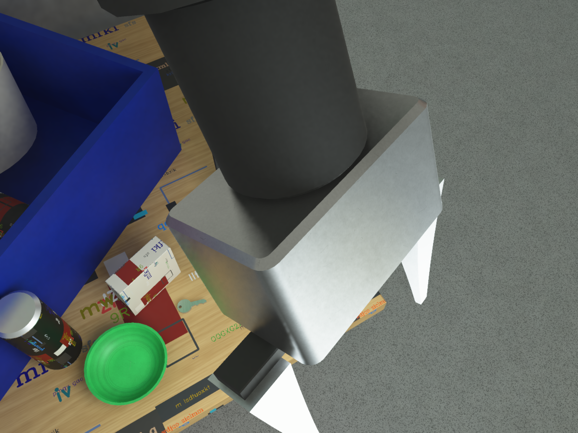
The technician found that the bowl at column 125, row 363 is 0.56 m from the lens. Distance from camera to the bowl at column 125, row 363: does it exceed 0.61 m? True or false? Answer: False.
